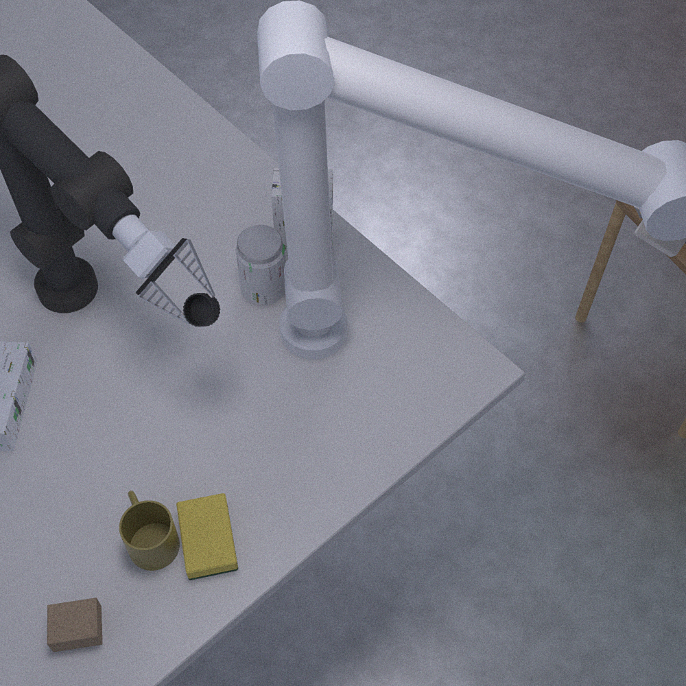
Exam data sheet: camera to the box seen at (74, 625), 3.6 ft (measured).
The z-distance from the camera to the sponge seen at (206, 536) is 3.8 ft.
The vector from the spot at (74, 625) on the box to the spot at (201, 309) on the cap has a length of 1.2 ft.
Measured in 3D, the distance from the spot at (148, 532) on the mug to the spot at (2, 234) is 1.7 ft.
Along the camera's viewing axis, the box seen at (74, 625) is 3.6 ft out.
